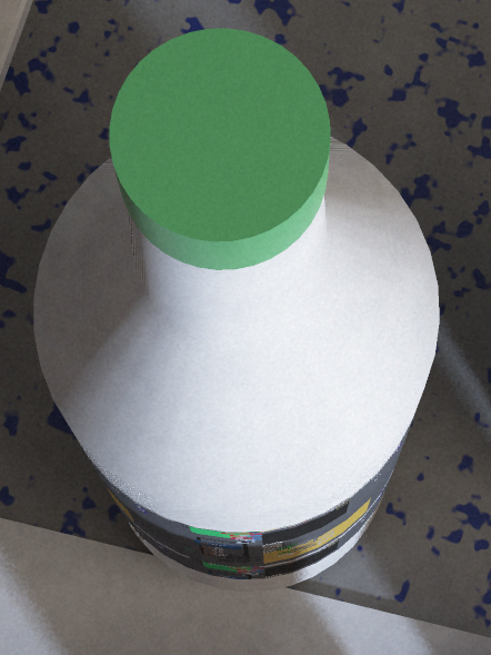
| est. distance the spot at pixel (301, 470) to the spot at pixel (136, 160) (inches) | 4 |
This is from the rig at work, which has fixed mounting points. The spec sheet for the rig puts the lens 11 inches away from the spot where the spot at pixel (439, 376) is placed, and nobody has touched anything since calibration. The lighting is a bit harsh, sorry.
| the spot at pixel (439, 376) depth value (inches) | 11 |
